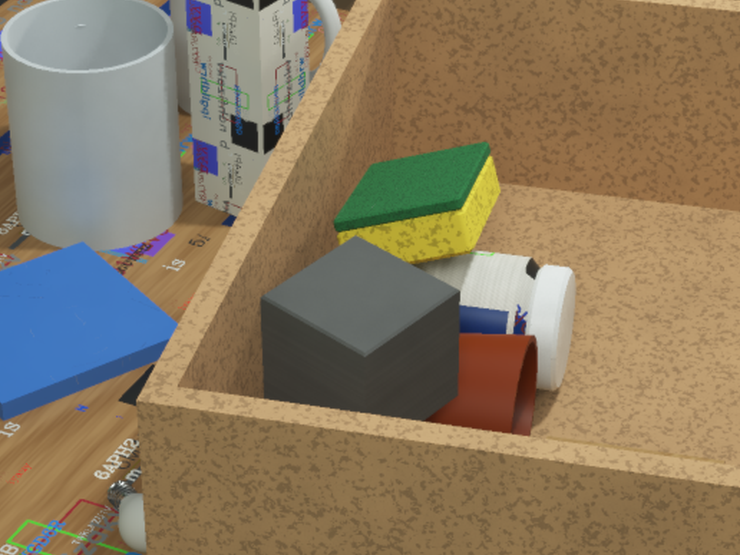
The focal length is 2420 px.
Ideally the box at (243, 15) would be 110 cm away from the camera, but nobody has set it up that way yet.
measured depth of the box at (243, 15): 121 cm
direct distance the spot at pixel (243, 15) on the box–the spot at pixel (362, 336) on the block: 28 cm
